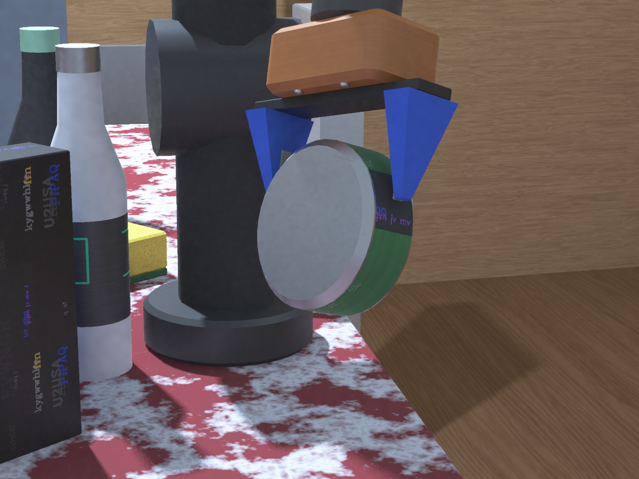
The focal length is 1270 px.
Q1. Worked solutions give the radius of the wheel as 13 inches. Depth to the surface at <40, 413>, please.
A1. 30.4 inches

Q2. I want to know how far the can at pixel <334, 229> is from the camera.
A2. 23.9 inches

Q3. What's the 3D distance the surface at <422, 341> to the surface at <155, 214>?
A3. 90.6 inches

